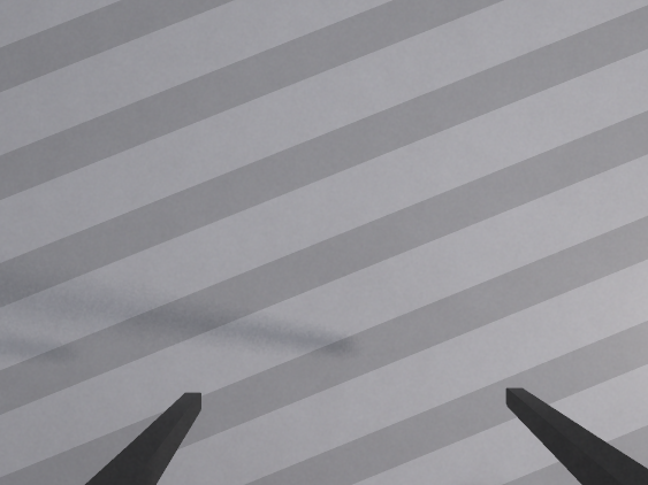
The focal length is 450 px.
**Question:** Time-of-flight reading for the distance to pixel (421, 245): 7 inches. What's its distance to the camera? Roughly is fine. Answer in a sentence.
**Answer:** In camera coordinates, pixel (421, 245) has a depth of 7 inches.

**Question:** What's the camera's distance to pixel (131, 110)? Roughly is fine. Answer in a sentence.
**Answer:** Along the camera's viewing axis, pixel (131, 110) is 7 inches out.

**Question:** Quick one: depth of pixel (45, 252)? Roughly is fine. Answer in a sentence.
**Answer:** The scene depth at pixel (45, 252) is 7 inches.

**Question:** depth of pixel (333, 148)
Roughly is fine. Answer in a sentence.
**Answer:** The z-distance from the camera to pixel (333, 148) is 7 inches.

